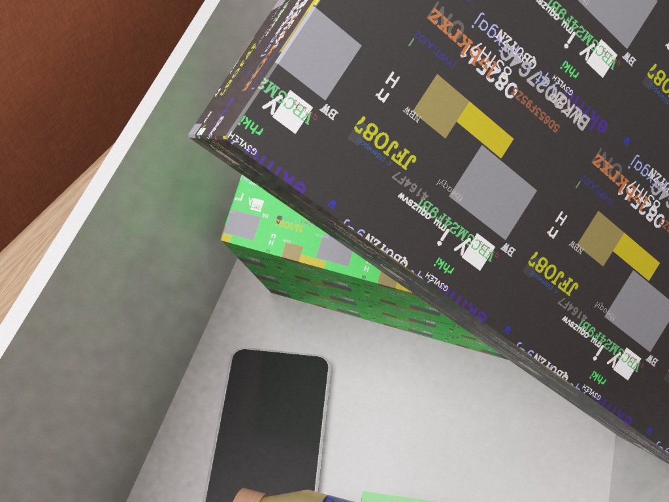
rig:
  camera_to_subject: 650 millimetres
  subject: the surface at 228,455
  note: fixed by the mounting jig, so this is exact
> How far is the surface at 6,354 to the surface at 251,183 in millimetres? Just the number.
217
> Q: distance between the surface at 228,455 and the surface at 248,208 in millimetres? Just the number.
231
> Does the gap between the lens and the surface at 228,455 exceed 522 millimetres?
Yes
